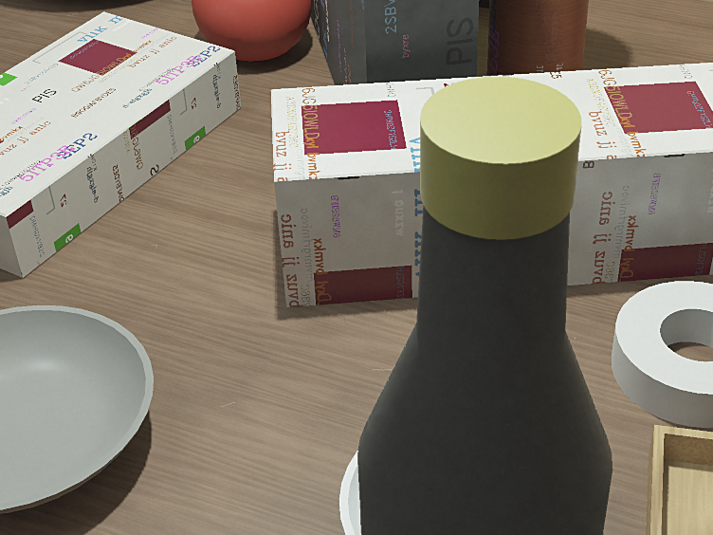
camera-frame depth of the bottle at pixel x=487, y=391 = 24 centimetres.
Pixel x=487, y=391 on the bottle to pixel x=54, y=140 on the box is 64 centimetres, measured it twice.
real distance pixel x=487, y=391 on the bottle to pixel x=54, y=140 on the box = 64 centimetres.
